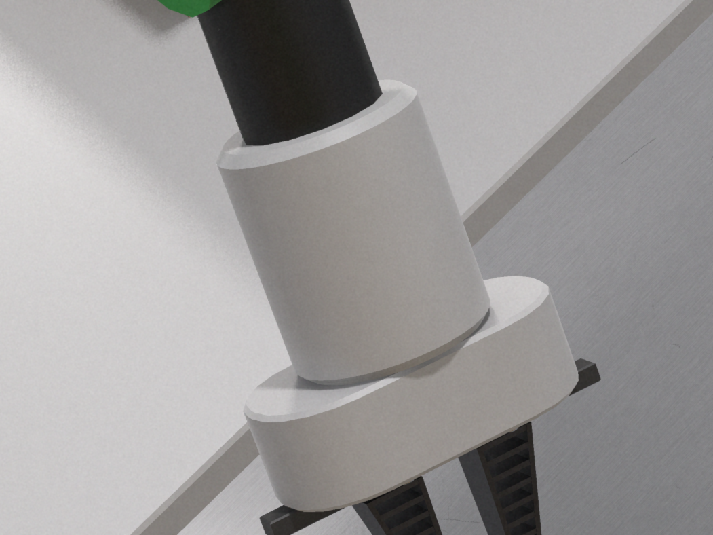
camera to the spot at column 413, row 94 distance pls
~738 millimeters
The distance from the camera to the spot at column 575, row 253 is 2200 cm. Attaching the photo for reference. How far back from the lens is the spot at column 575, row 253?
I think there's been a mix-up: it looks like 2207 millimeters, not 2200 cm.
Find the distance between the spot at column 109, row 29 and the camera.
~1244 millimeters
